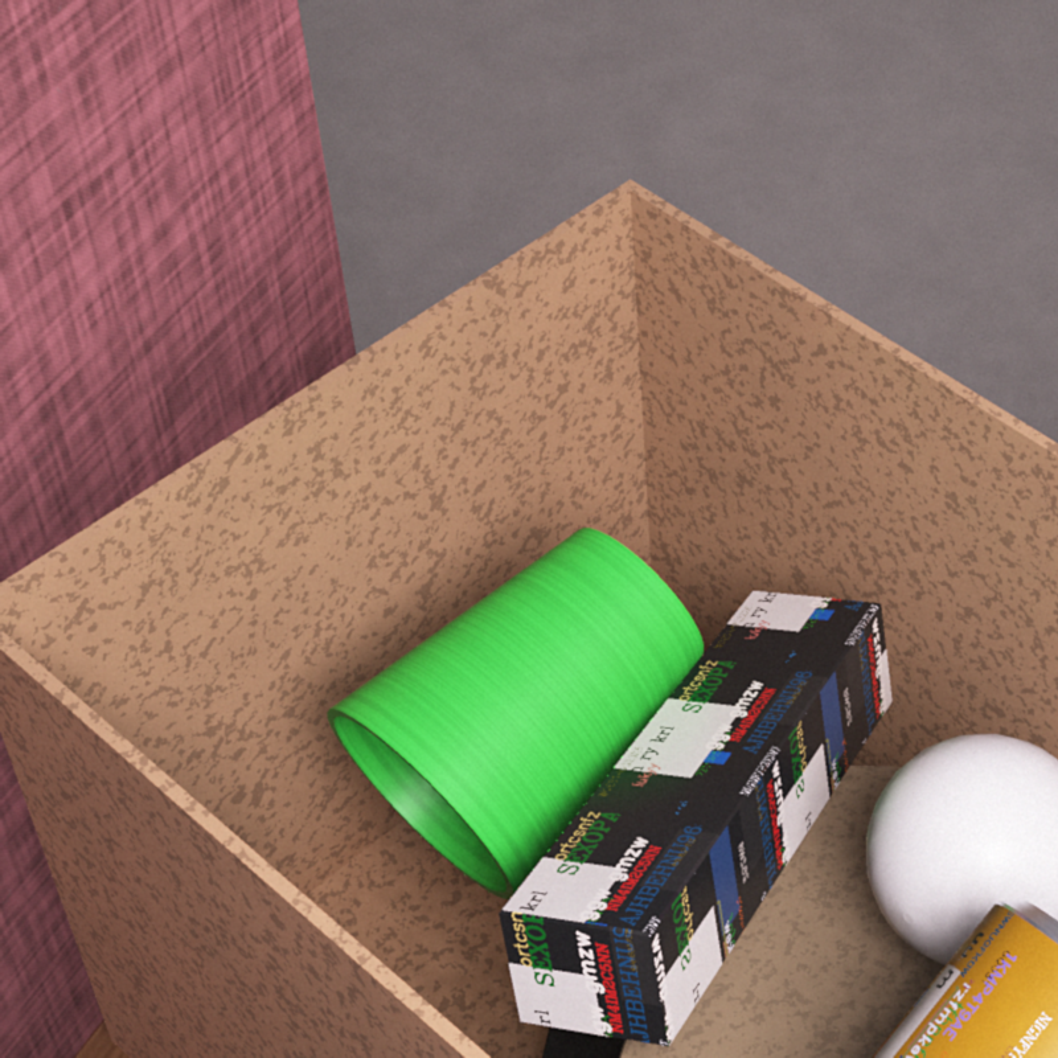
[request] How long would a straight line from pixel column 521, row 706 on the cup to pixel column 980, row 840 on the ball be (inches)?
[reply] 5.9
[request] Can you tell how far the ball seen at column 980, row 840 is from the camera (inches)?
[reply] 26.6
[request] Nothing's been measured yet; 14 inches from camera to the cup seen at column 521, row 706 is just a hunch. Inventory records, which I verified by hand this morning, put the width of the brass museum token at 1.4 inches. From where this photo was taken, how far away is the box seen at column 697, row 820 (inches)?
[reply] 27.9
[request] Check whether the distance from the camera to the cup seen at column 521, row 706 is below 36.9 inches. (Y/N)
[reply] Y
